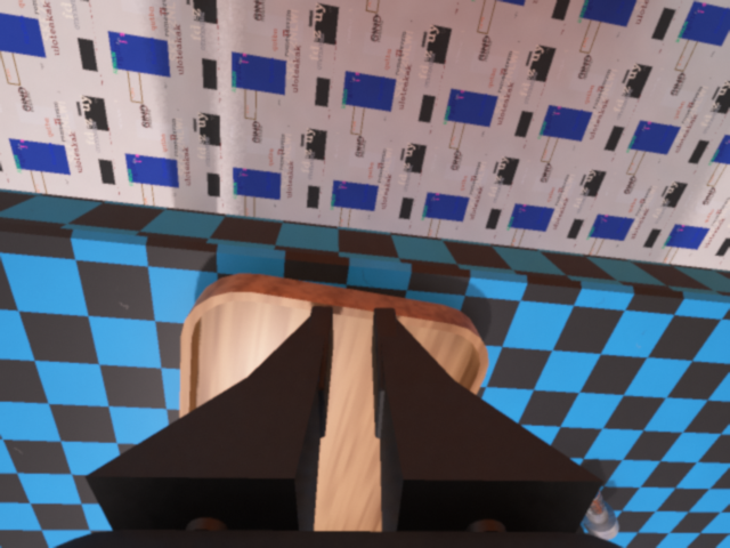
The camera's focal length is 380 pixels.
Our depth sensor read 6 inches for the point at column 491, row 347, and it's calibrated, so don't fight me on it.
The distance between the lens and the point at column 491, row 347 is 6 inches.
